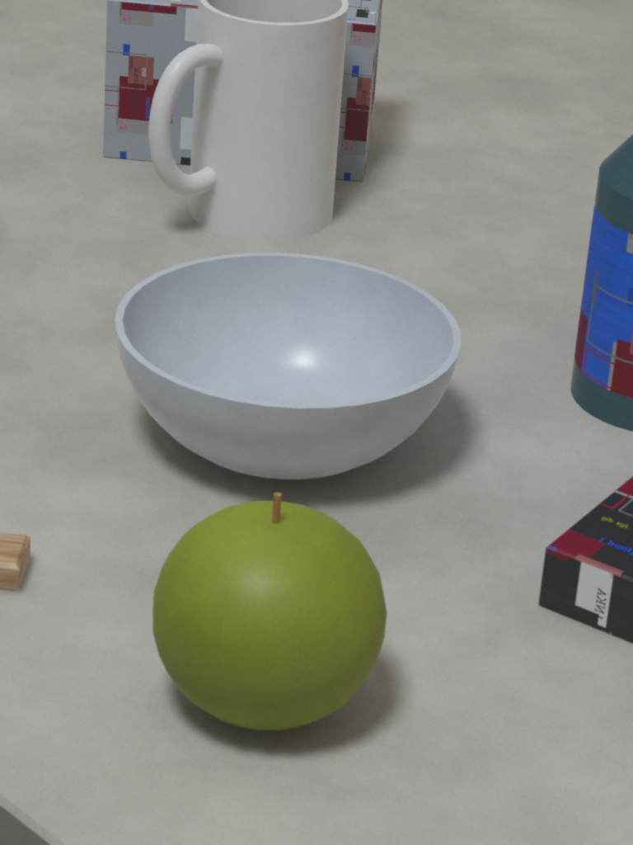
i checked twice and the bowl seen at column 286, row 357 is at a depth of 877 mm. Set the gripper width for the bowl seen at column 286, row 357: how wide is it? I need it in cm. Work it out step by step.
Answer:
Distance from the camera = 87.7 cm (given)
Opposite edges: (124, 365), (455, 365)
Apparent span = 455 - 124 = 331 px
Focal length ~ 2440 px
True span = distance from the camera * apparent span / focal length = 87.7 * 331 / 2440 = 11.9 cm
